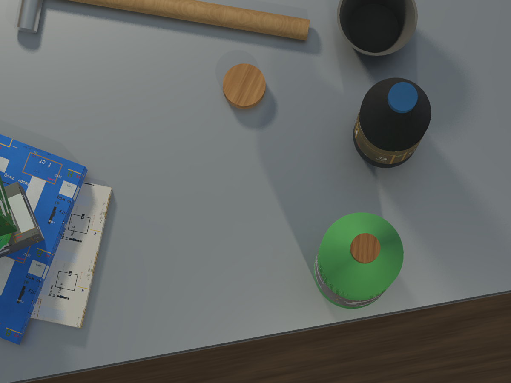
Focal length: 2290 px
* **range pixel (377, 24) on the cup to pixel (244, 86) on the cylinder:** 0.17 metres
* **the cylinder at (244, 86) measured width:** 0.05 metres
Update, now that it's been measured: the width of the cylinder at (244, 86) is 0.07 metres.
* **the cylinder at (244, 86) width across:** 0.07 metres
